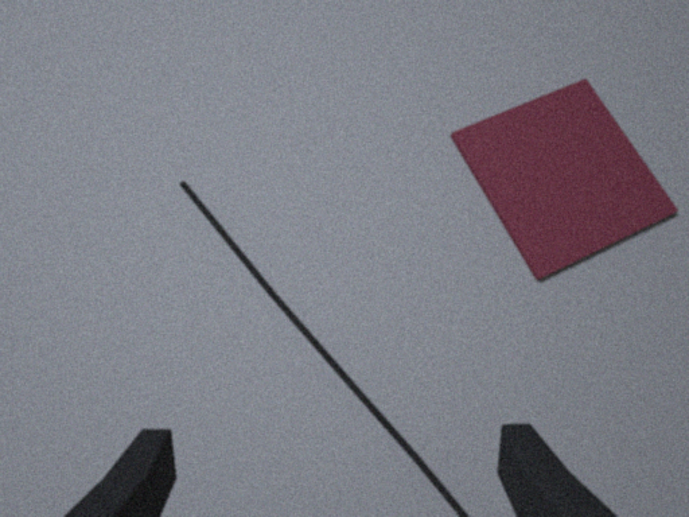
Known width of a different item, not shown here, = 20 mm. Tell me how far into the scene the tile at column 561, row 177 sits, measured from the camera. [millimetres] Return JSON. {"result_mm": 269}
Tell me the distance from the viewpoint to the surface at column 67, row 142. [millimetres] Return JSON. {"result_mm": 259}
